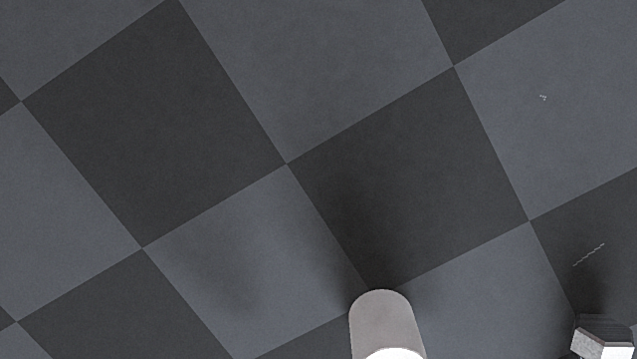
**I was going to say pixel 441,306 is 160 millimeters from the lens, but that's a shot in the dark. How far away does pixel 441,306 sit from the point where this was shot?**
146 millimeters

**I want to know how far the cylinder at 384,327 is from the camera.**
126 millimeters

